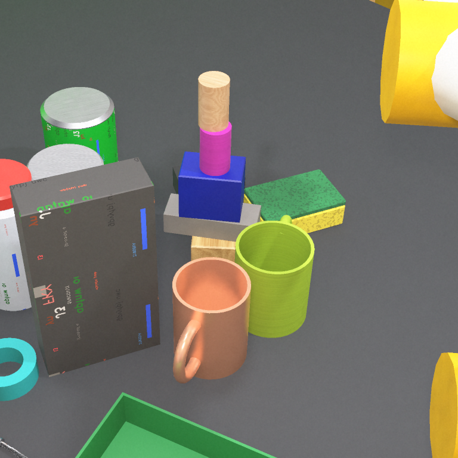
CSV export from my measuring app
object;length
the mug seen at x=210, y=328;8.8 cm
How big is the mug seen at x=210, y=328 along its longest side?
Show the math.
Real span ≈ 8.8 cm (as stated)
There's nothing to calculate: the length is 8.8 cm.
